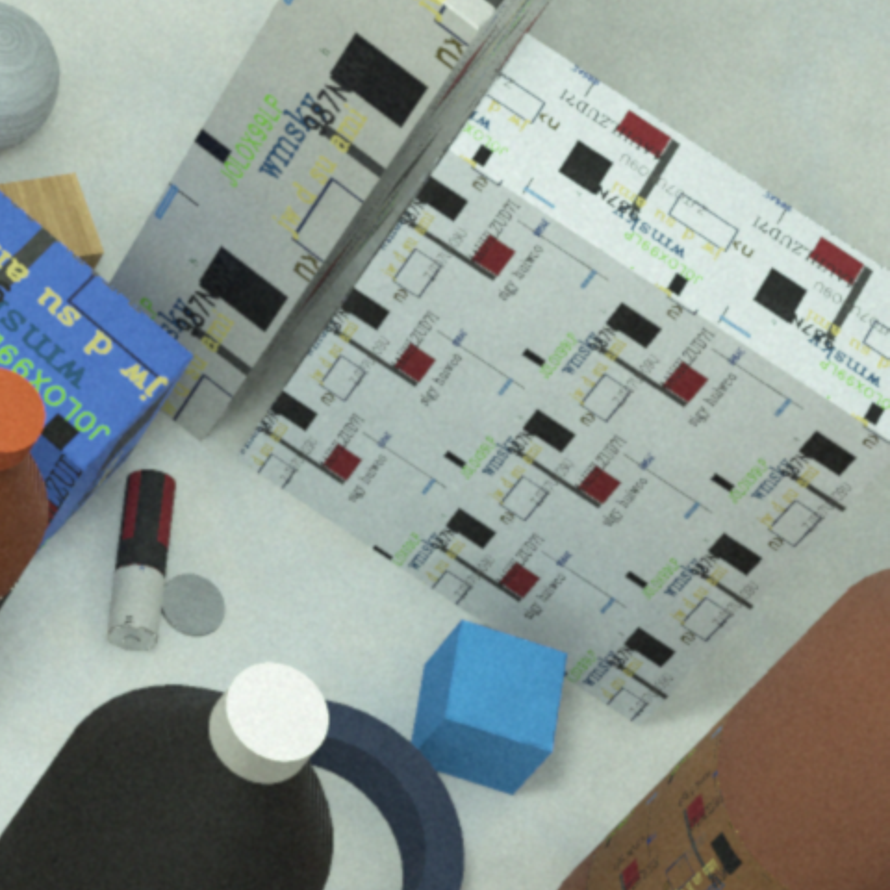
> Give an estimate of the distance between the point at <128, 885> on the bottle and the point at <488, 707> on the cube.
about 0.33 m
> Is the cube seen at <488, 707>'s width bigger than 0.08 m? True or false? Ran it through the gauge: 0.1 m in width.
true
